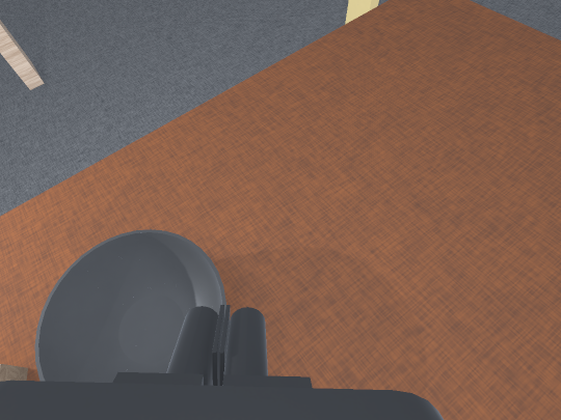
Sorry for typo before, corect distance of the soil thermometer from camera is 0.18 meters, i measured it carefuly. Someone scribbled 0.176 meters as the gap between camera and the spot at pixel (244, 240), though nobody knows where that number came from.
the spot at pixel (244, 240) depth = 0.35 meters
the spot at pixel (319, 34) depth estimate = 1.931 meters
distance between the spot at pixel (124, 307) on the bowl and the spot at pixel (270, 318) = 0.141 meters
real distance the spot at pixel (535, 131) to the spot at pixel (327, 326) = 0.334 meters
